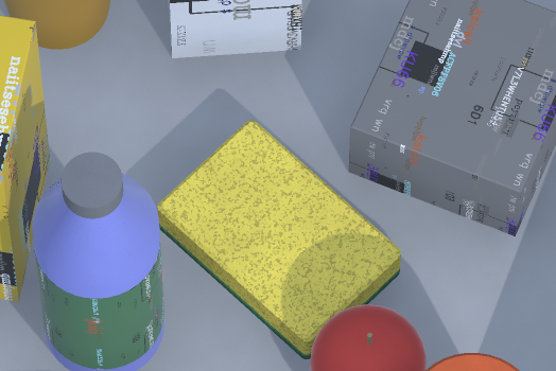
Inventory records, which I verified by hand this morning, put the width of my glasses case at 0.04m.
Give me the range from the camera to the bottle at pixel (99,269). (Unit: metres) 2.26m
